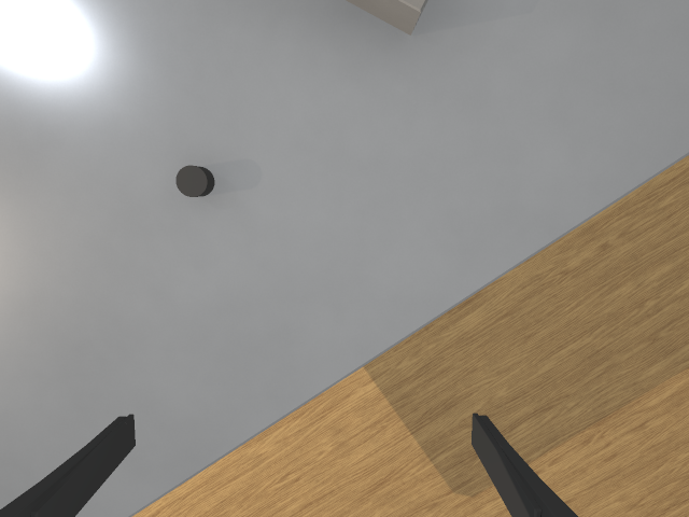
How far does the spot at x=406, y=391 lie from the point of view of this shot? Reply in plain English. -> The depth is 48.2 inches.
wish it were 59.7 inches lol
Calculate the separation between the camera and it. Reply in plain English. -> Depth: 48.2 inches.
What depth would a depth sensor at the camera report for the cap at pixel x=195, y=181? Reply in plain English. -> Close to 8.6 inches.
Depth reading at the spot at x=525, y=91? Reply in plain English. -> Approximately 8.8 inches.
